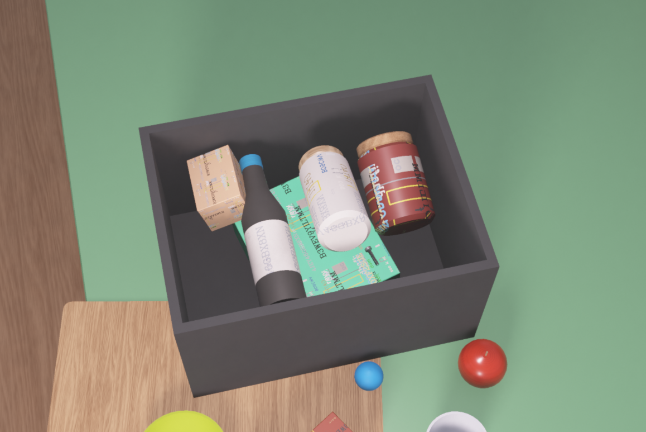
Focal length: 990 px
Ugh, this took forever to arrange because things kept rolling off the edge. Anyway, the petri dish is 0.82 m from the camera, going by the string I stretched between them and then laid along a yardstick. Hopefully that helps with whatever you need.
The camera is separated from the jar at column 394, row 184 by 1.3 m.
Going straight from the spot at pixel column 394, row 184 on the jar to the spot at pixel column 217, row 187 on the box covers 0.2 m.
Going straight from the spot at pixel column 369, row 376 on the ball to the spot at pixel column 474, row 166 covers 0.4 m.
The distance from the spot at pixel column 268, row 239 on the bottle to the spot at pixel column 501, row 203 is 0.4 m.
